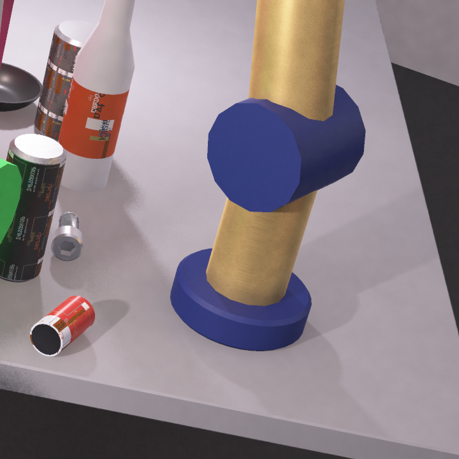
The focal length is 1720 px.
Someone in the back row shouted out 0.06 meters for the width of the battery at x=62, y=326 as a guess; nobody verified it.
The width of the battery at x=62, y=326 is 0.03 meters.
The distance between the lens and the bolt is 1.65 meters.
